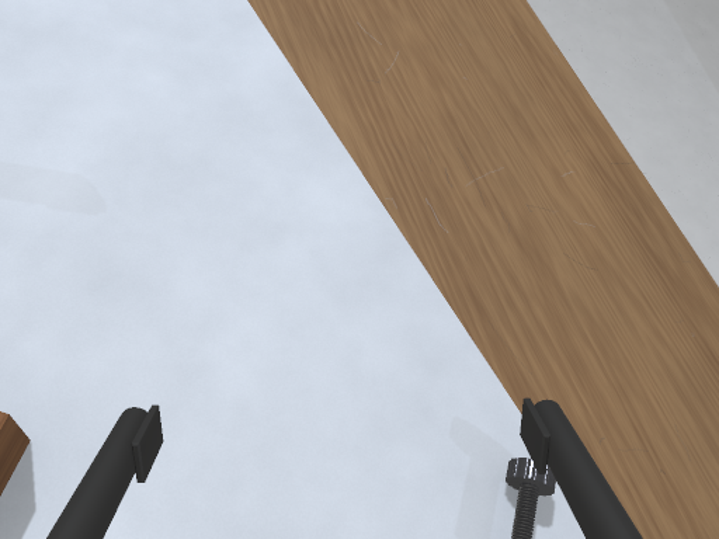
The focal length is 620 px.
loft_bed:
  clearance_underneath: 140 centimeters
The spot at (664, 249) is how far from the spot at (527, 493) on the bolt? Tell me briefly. Around 17.7 centimeters.
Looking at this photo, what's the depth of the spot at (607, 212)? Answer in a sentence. It's roughly 34.7 centimeters from the lens.
